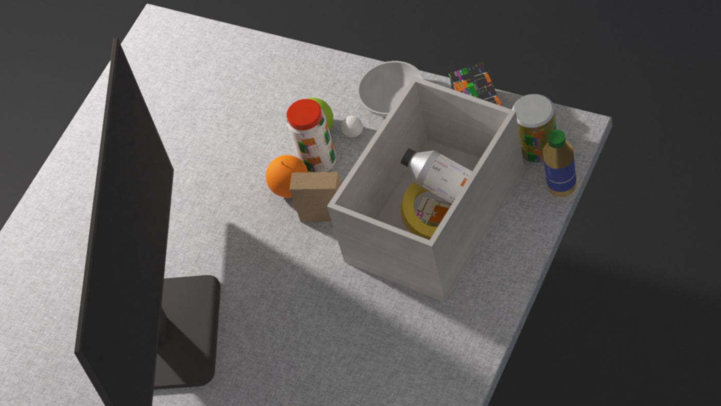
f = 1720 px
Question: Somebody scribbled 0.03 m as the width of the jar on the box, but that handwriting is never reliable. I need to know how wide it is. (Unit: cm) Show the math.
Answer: Distance ≈ 303.5 cm
Opposite edges: (292, 141), (328, 130)
Size in pixels = √((328 − 292)² + (141 − 130)²) = 38 px
Real size = distance × size in pixels / focal length = 303.5 × 38 / 1720 = 6.7 cm
